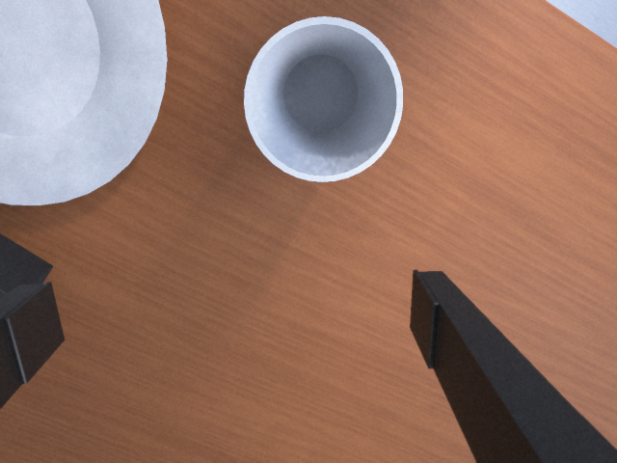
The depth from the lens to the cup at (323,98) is 28 cm.
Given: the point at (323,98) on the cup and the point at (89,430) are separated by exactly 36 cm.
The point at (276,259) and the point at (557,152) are 22 cm apart.
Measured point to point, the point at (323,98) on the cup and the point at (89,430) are 36 cm apart.
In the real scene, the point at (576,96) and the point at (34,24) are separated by 36 cm, point to point.
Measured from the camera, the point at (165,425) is 41 cm away.
